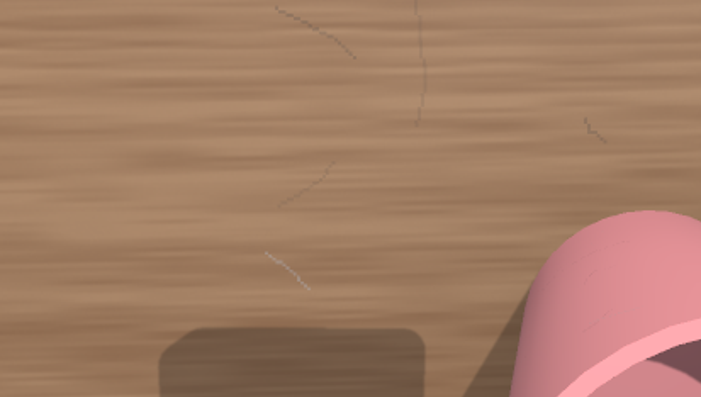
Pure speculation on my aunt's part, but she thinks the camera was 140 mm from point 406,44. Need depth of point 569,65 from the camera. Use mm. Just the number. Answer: 194
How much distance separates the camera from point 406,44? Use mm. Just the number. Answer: 196
